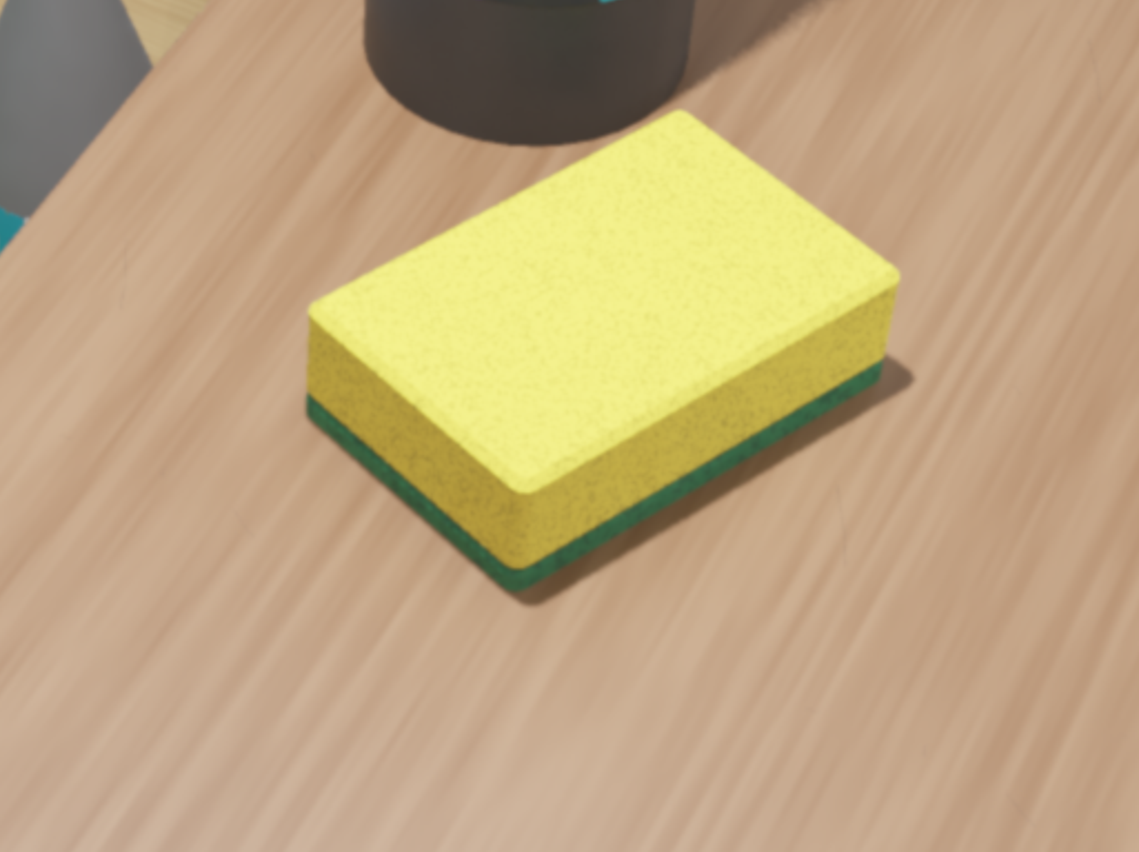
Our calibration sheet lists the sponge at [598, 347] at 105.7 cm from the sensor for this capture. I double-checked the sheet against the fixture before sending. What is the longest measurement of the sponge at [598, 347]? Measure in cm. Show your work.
Depth: about 105.7 cm, as given
Endpoints: (374, 473), (818, 212)
Span in the image = sqrt((818 - 374)^2 + (473 - 212)^2) = 515 px
Focal length: about 3800 px
Physical span = depth * span in the image / focal length = 105.7 * 515 / 3800 = 14.3 cm
